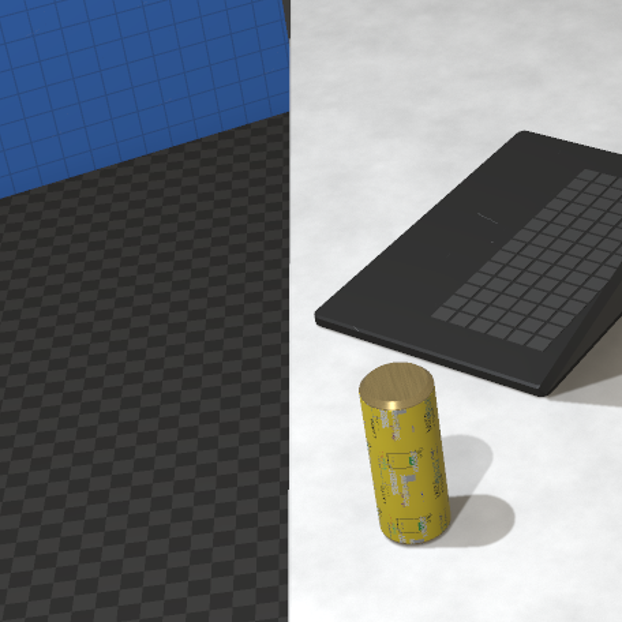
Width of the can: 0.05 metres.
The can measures 0.05 metres across.
